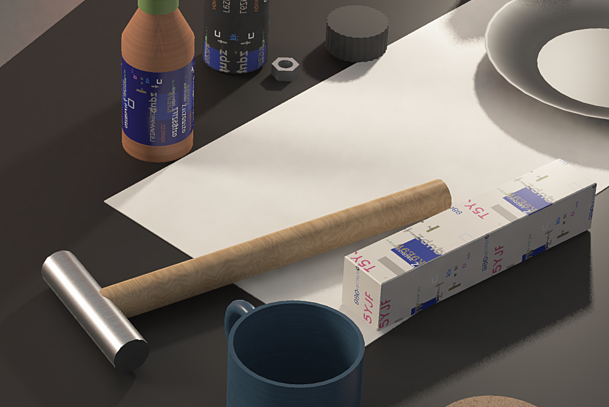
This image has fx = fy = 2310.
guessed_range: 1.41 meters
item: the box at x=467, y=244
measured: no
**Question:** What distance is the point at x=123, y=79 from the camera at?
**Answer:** 1.72 meters

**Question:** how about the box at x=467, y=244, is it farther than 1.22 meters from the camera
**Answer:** Yes

